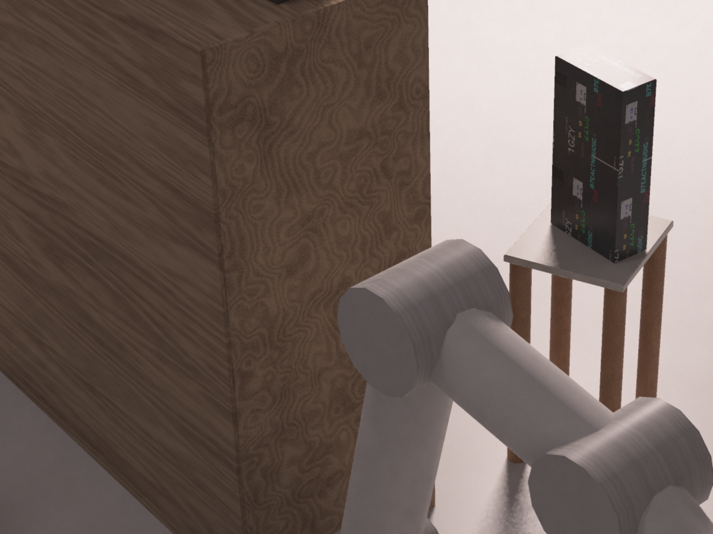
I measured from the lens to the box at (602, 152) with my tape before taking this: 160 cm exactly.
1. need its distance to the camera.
160 cm
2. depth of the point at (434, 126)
235 cm
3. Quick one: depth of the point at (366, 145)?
148 cm
